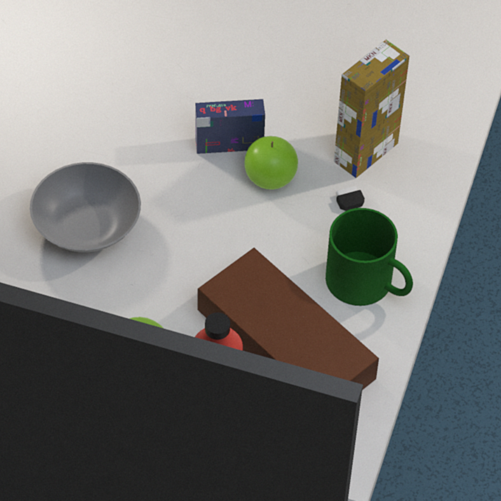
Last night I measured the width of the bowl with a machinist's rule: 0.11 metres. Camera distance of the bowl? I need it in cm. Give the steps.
Actual span: about 11.0 cm, as given
Opposite edges: (30, 207), (140, 207)
Span in pixels = 140 - 30 = 110 px
Focal length: about 1890 px
Depth = focal length * actual span / span in pixels = 1890 * 11.0 / 110 = 189.0 cm
